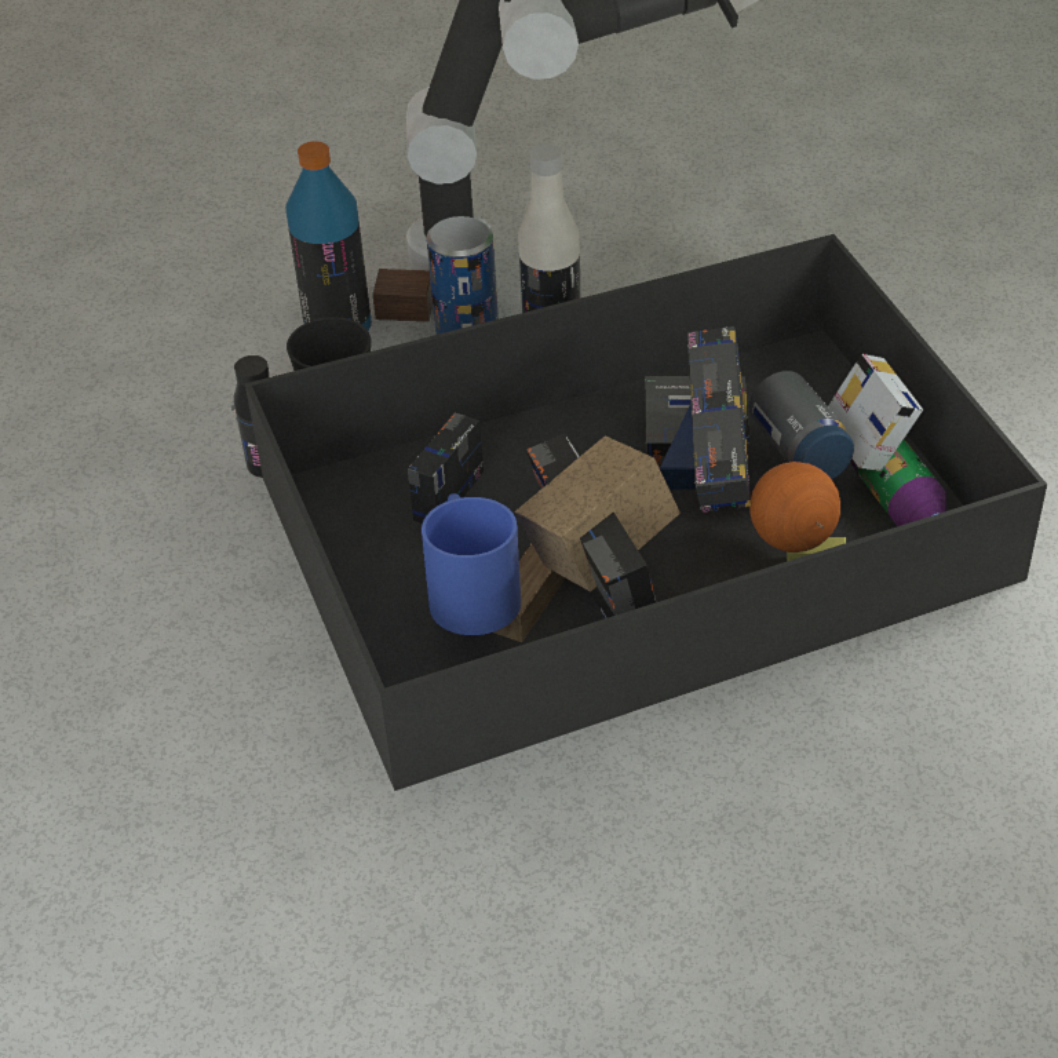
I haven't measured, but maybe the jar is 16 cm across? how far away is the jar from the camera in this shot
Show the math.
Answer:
Physical size ≈ 5.9 cm
Opposite edges: (776, 448), (825, 406)
Size in the image = √((825 − 776)² + (448 − 406)²) = 65 px
Focal length ≈ 1850 px
Distance = focal length × physical size / size in the image = 1850 × 5.9 / 65 = 167.9 cm
